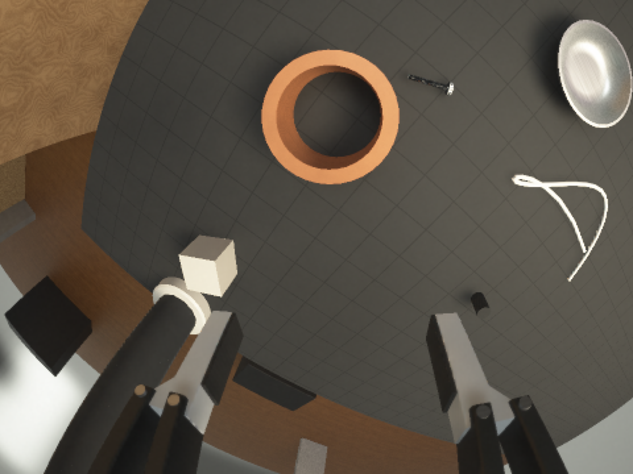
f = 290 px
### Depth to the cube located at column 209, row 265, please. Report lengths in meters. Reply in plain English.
Roughly 0.272m.

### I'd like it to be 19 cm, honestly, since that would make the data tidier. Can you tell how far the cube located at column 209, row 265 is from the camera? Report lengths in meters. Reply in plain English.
0.272m.

